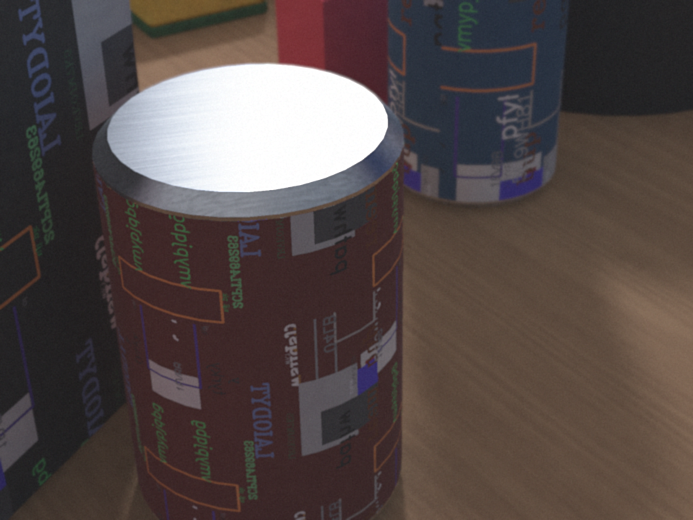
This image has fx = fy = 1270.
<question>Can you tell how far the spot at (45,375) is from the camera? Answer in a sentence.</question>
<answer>The camera sees the spot at (45,375) at a depth of 345 mm.</answer>
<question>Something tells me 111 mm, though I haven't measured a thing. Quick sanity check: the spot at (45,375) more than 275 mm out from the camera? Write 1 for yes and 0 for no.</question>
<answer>1</answer>
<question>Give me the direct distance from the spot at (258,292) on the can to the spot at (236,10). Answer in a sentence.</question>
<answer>Taking depth into account, the spot at (258,292) on the can and the spot at (236,10) are 383 mm apart.</answer>
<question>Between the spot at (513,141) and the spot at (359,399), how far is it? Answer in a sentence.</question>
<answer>Going straight from the spot at (359,399) to the spot at (513,141) covers 181 mm.</answer>
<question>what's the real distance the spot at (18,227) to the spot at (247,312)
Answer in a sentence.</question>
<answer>The direct distance between the spot at (18,227) and the spot at (247,312) works out to 72 mm.</answer>
